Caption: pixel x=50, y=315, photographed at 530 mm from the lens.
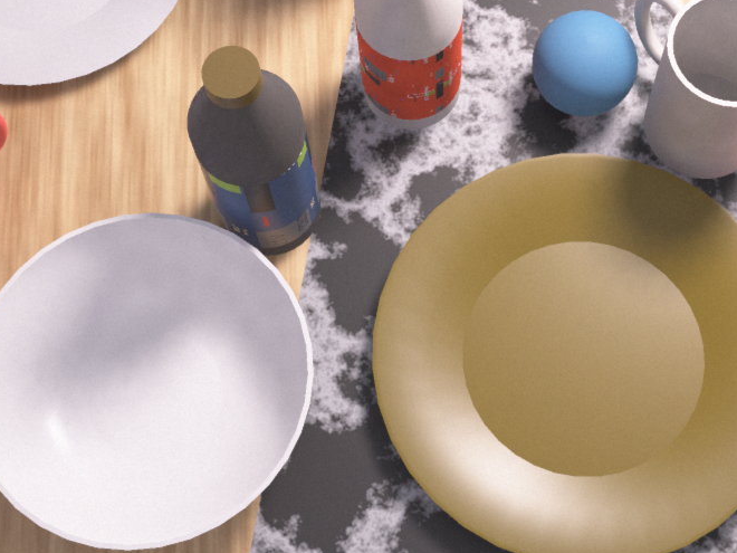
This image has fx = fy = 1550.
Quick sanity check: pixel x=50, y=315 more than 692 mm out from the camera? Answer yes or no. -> no
